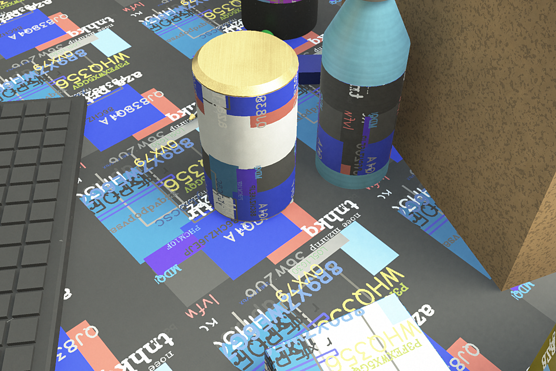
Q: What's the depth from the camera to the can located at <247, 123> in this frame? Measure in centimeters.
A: Roughly 38.9 centimeters.
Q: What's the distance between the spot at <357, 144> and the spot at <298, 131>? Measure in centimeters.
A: Roughly 8.9 centimeters.
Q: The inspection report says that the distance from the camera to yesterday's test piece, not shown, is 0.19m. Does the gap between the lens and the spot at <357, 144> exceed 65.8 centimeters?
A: Nope.
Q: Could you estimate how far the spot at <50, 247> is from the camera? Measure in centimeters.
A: Roughly 42.8 centimeters.
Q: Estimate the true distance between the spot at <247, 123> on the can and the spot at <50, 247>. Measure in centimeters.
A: Roughly 16 centimeters.
